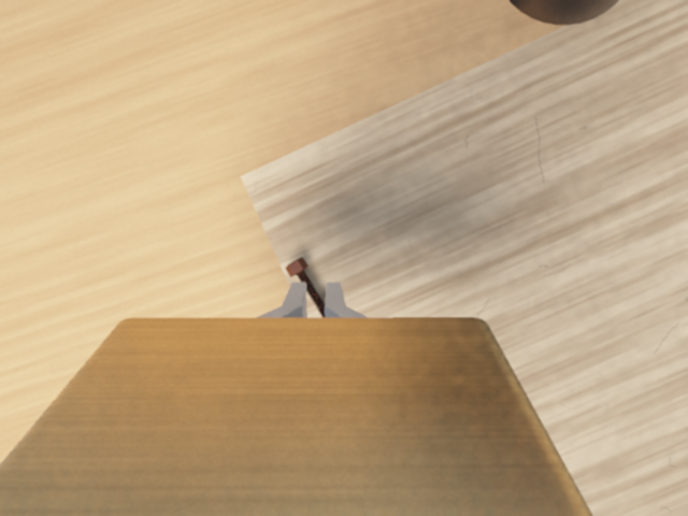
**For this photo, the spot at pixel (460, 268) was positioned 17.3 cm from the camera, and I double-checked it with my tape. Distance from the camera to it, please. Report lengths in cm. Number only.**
17.3

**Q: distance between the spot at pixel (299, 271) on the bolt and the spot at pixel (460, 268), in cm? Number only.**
6.2

